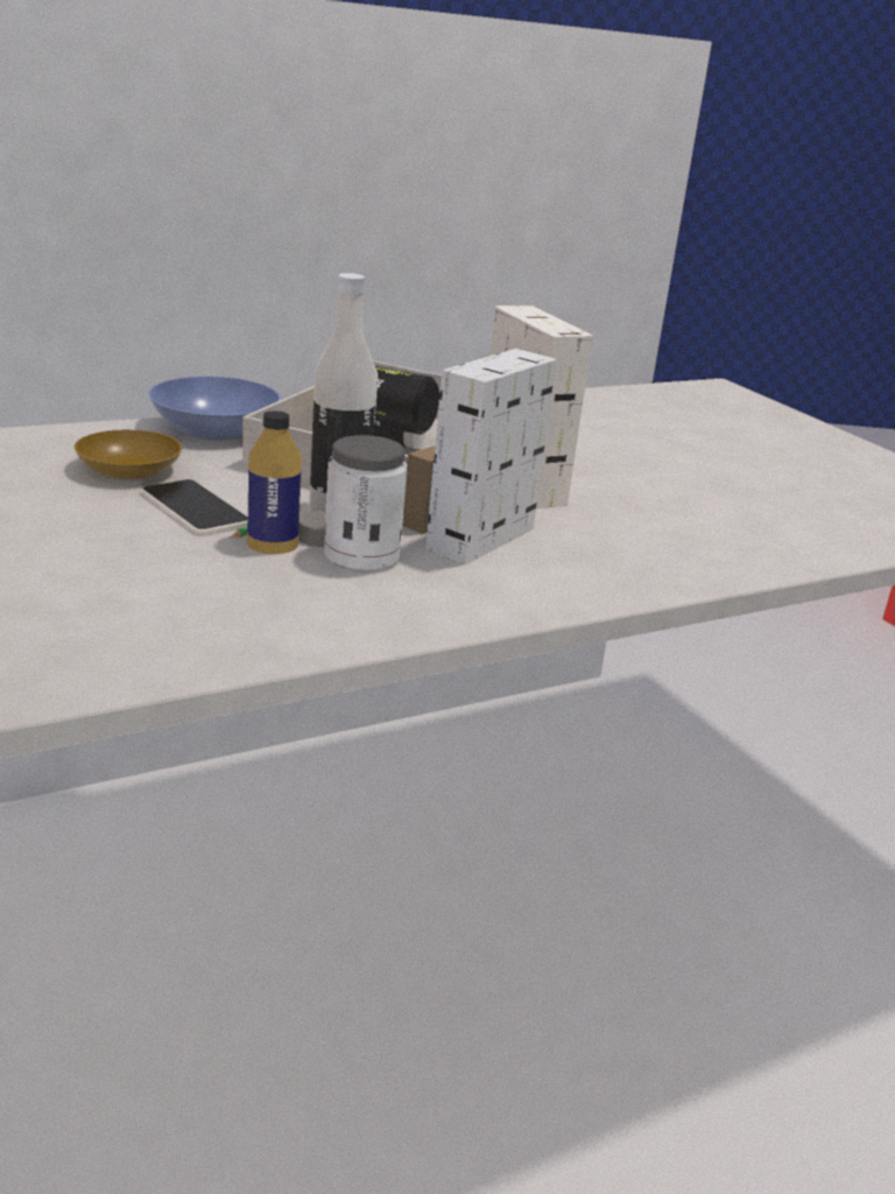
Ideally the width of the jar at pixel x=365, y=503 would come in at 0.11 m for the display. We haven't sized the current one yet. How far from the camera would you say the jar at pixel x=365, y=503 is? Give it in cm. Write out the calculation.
Actual size ~ 8.6 cm
Edges: (327, 500), (402, 506)
Apparent size = sqrt((402 - 327)**2 + (506 - 500)**2) = 75 px
Focal length ~ 1160 px
Depth = focal length * actual size / apparent size = 1160 * 8.6 / 75 = 133.0 cm
